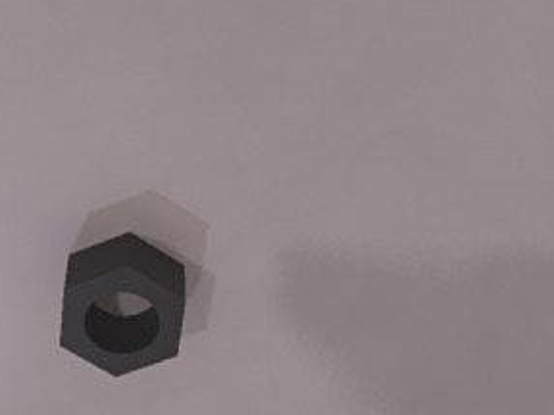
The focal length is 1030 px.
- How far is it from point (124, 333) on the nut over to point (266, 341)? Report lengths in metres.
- About 0.03 meters
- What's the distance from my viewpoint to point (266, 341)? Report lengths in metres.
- About 0.24 meters
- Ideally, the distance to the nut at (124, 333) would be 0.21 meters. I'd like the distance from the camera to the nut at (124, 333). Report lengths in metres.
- About 0.23 meters
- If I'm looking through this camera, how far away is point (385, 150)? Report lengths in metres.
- About 0.22 meters
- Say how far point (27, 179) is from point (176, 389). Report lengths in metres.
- About 0.07 meters
